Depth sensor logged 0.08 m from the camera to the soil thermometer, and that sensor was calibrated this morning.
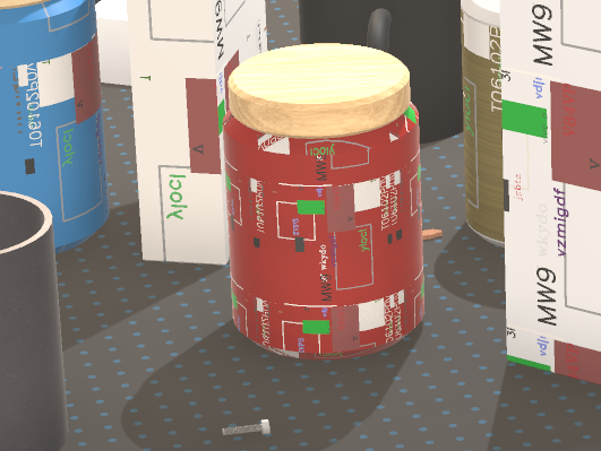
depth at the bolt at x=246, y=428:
1.38 m.
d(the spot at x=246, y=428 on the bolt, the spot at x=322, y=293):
0.08 m.
